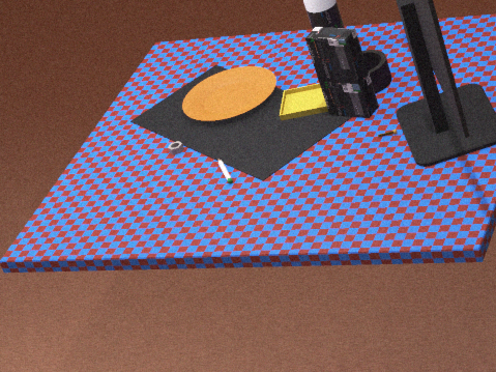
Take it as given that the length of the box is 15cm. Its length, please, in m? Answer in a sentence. The overall length of the box works out to 0.15 m.
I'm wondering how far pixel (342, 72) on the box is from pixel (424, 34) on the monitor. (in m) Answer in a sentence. A string stretched from pixel (424, 34) on the monitor to pixel (342, 72) on the box would measure 0.2 m.
